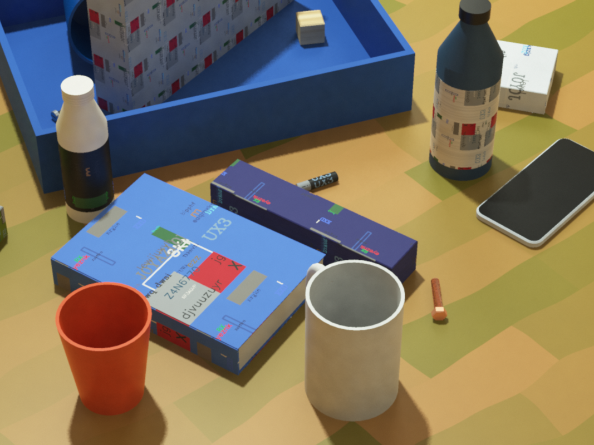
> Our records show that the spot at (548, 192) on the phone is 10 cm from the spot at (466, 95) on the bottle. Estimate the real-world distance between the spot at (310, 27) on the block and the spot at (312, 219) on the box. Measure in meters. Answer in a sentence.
A string stretched from the spot at (310, 27) on the block to the spot at (312, 219) on the box would measure 0.24 metres.
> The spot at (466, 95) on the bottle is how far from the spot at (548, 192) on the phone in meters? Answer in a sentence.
The direct distance between the spot at (548, 192) on the phone and the spot at (466, 95) on the bottle works out to 0.1 metres.
